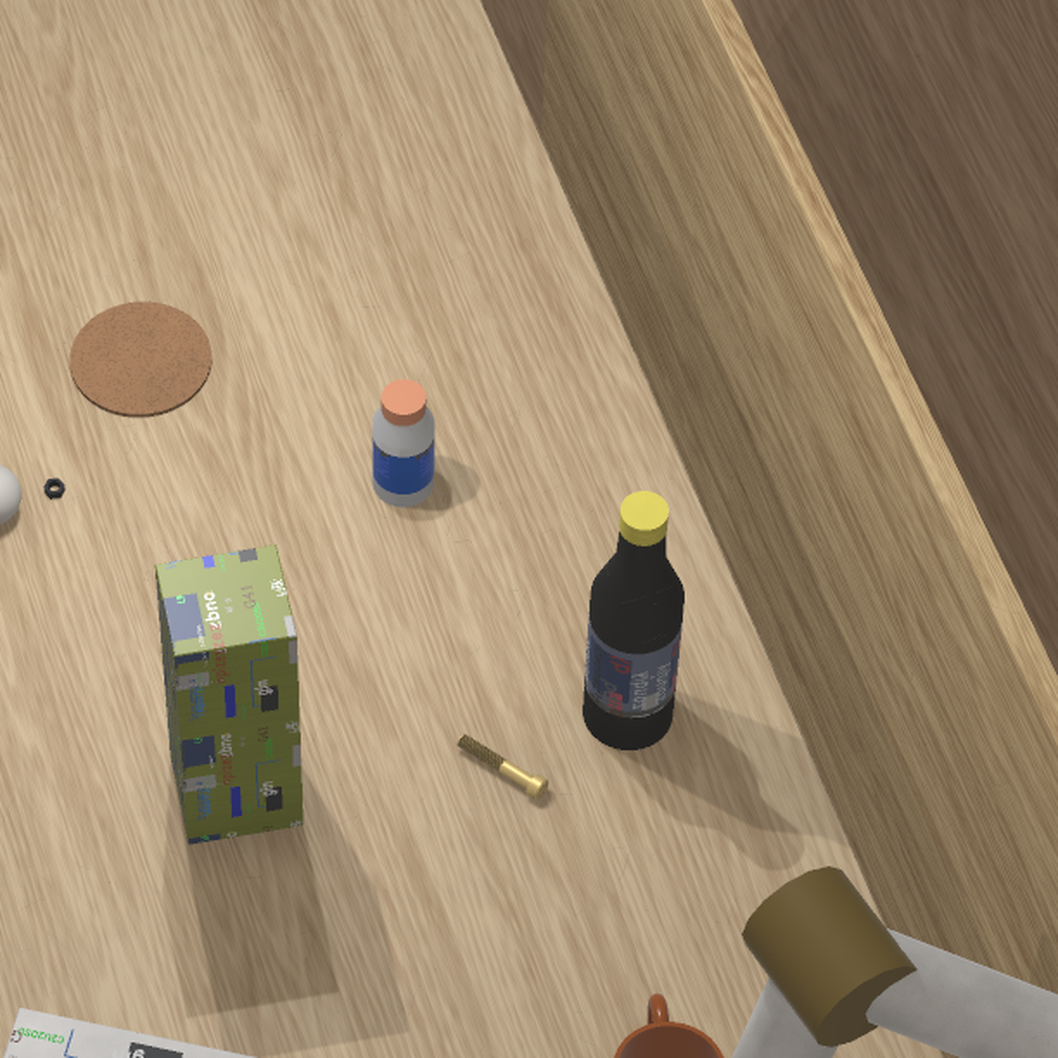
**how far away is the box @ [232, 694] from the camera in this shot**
about 2.68 m

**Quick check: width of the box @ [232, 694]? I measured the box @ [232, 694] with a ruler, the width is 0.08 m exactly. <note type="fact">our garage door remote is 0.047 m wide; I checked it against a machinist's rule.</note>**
0.08 m

